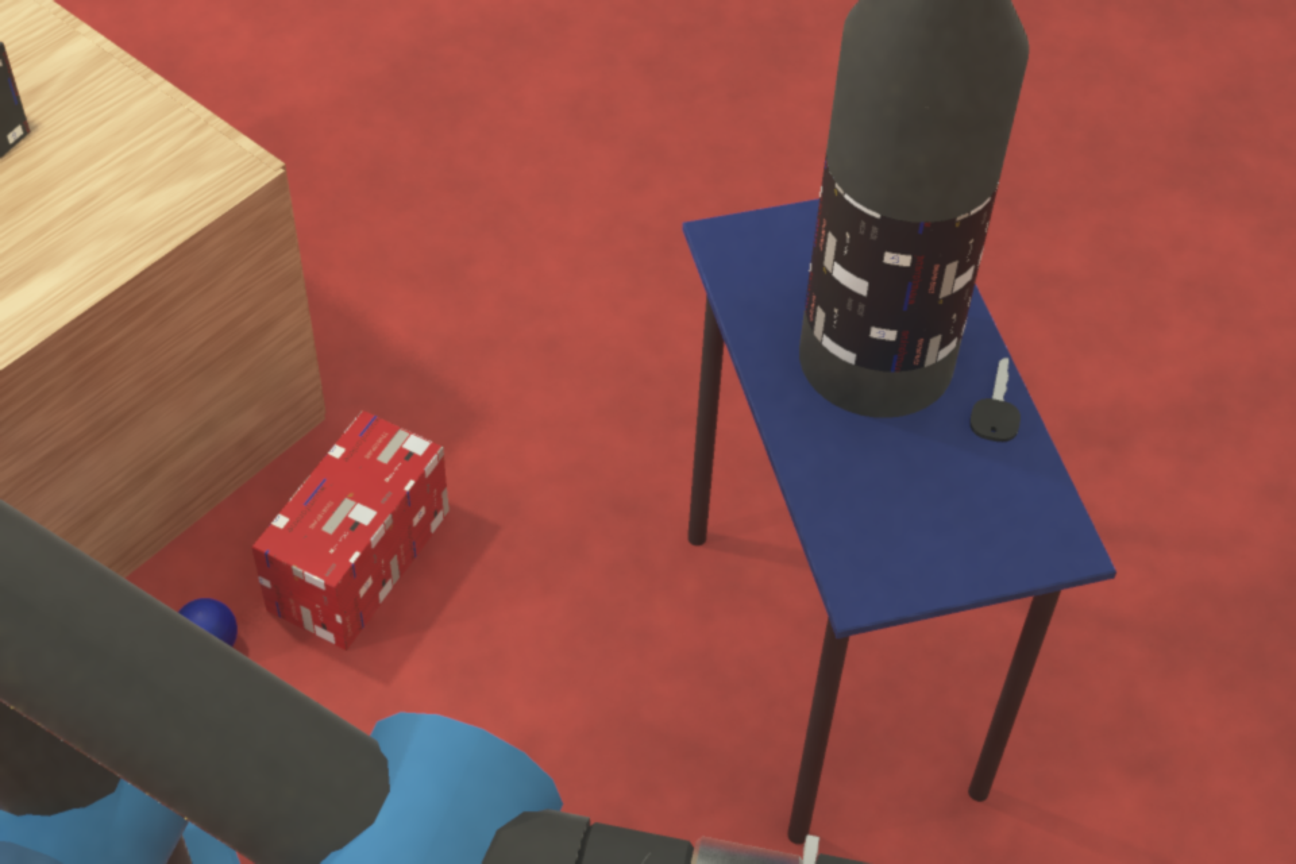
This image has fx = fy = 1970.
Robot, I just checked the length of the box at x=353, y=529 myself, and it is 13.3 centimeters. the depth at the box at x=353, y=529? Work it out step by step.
Actual size = 13.3 cm (given)
Edges: (284, 619), (419, 436)
Size in pixels = sqrt((419 - 284)**2 + (619 - 436)**2) = 227 px
Distance = focal length * actual size / size in pixels = 1970 * 13.3 / 227 = 115.4 cm
